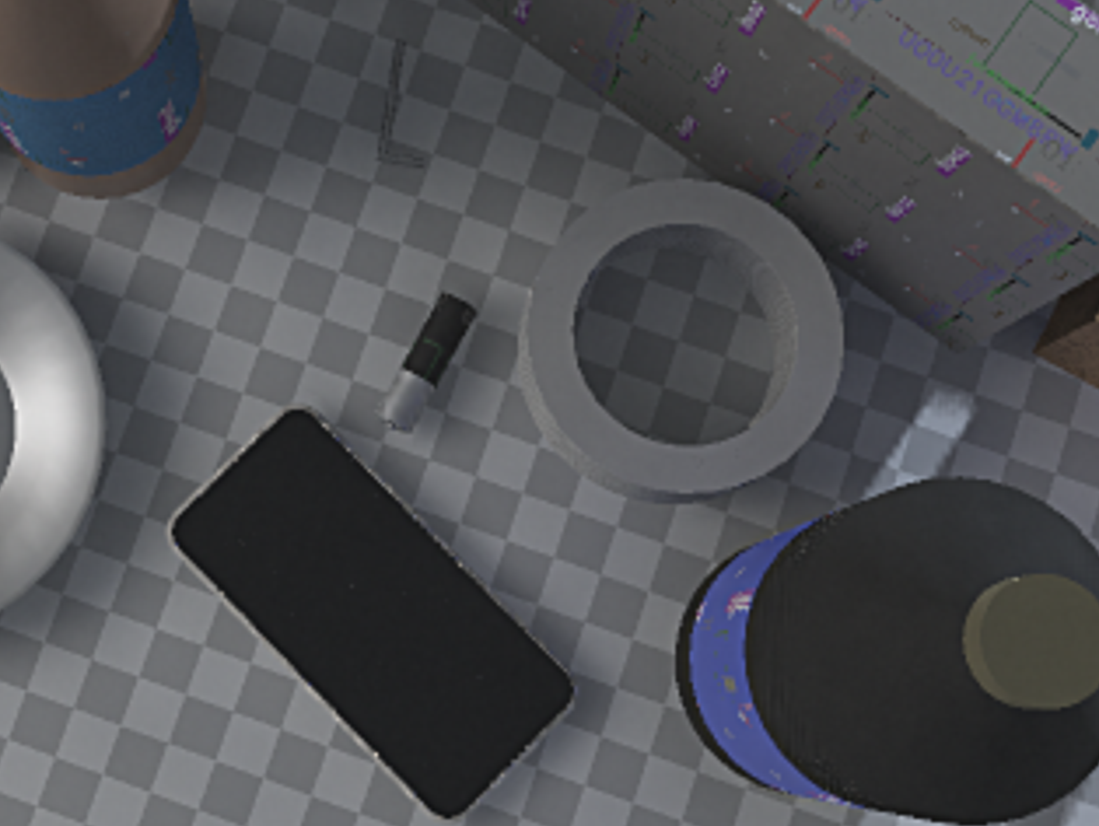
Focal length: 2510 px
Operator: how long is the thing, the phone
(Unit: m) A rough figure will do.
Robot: 0.14 m.
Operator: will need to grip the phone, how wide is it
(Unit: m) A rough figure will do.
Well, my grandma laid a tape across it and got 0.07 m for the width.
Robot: 0.07 m.
